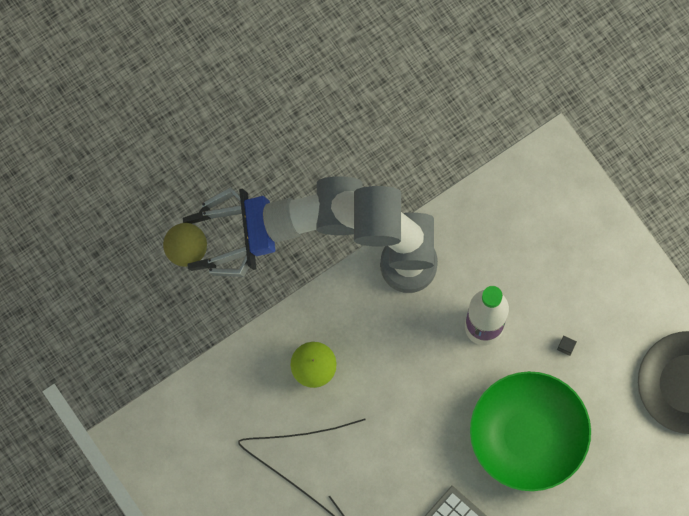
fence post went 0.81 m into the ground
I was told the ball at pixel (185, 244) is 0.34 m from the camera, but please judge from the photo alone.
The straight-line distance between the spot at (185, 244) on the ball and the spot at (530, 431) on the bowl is 0.61 m.
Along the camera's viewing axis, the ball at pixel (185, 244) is 3.83 m out.
